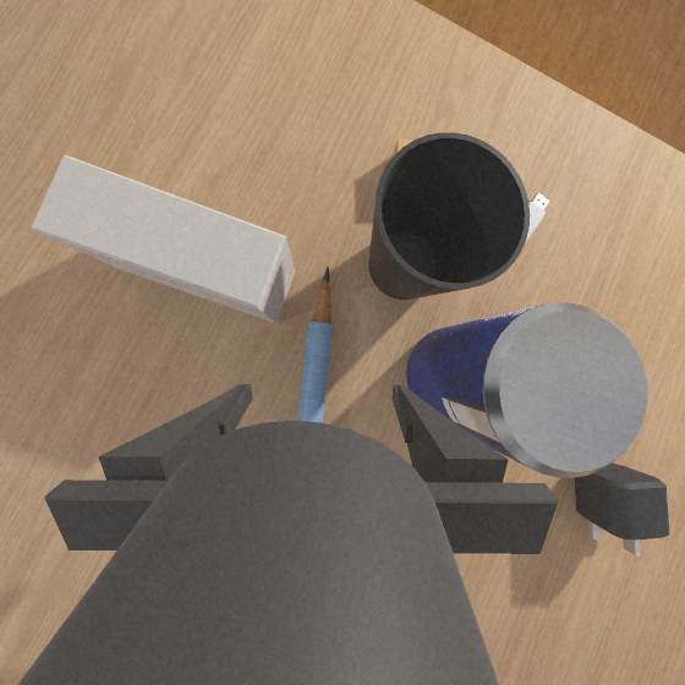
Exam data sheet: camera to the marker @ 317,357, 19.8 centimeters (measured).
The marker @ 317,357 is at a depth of 19.8 centimeters.
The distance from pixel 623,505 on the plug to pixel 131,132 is 44.4 centimeters.
